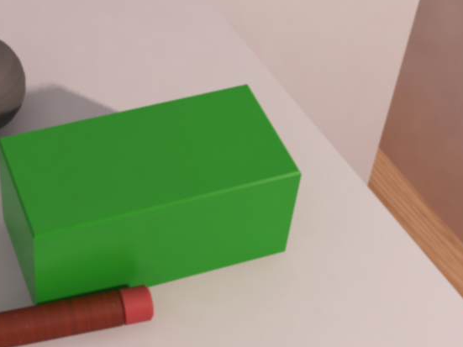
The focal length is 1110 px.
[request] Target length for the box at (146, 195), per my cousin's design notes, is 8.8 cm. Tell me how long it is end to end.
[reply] 10.3 cm
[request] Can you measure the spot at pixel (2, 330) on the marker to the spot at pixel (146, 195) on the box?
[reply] 6.4 cm
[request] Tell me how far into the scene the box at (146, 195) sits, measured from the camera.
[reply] 35.9 cm
